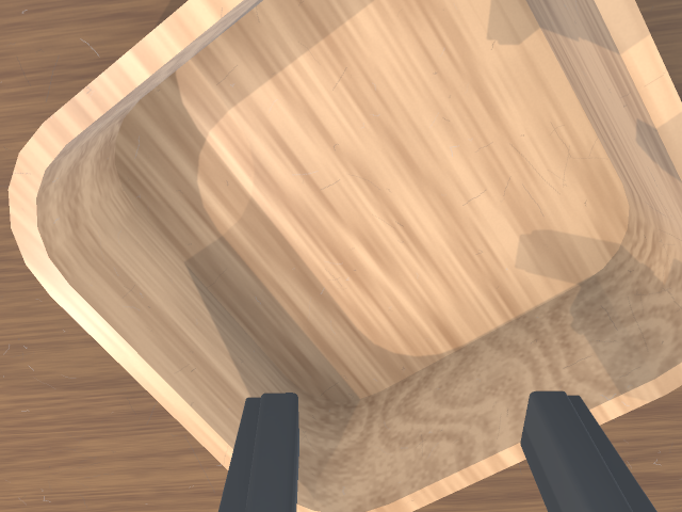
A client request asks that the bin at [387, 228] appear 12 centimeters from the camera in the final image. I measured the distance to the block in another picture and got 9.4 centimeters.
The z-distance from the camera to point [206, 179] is 23.2 centimeters.
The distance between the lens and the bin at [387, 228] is 24.1 centimeters.
